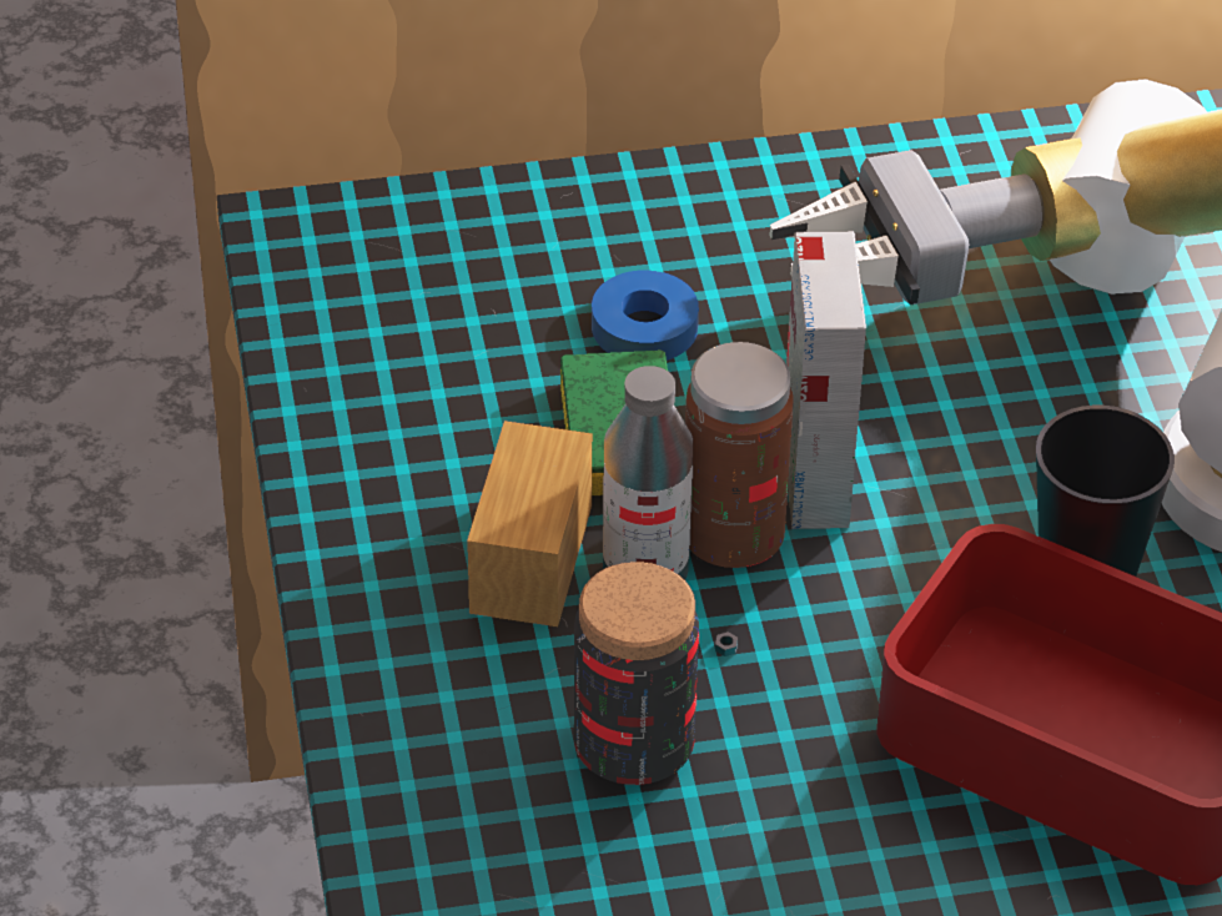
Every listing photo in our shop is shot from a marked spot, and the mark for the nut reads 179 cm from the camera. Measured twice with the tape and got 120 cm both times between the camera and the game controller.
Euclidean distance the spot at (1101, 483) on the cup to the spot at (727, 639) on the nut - 21 cm
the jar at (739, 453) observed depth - 176 cm
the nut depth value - 179 cm
